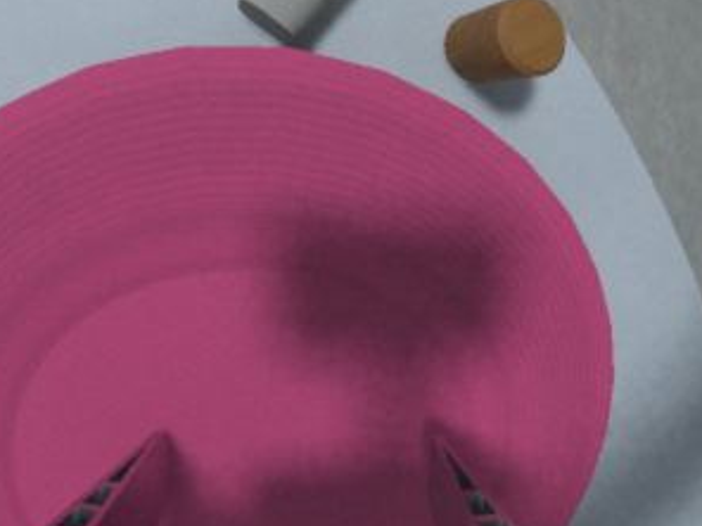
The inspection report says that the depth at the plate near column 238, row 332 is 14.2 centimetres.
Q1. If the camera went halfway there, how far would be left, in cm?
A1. Going by the figure you gave, it's 7.1cm.

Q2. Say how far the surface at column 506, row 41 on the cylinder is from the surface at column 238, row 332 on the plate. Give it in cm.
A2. It comes to 10.5cm.

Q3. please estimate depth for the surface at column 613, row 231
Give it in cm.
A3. That's 17.7cm.

